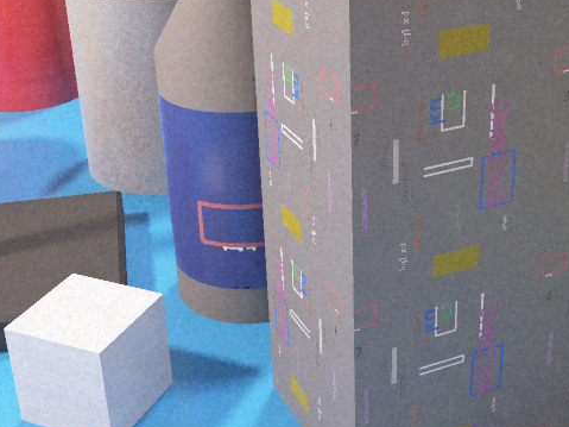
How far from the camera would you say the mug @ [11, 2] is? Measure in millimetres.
About 547 mm
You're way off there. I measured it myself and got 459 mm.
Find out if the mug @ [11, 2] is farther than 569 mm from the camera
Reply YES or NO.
NO
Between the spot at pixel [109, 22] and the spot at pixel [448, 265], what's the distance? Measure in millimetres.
About 194 mm
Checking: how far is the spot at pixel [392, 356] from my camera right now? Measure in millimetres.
About 225 mm
